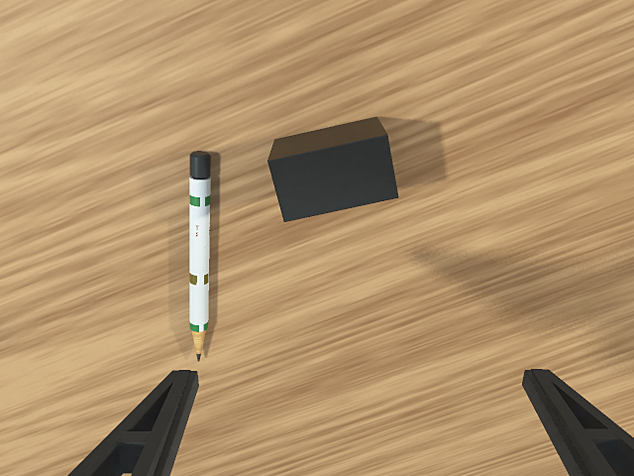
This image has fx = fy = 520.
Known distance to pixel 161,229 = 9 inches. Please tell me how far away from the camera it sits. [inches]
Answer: 9 inches
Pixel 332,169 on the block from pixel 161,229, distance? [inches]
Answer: ~3 inches
